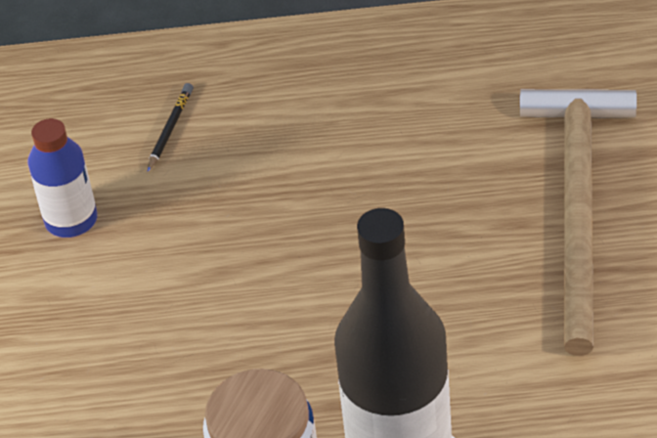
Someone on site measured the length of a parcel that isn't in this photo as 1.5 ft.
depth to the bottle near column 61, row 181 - 5.7 ft
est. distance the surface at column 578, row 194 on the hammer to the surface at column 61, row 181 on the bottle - 1.5 ft
